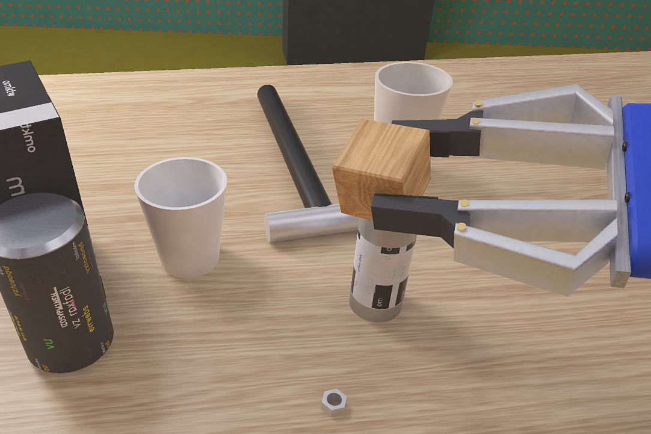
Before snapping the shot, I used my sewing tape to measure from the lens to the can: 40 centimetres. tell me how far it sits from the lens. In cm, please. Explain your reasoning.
Depth ≈ 40.0 cm (your figure)
So the depth is 40.0 cm.
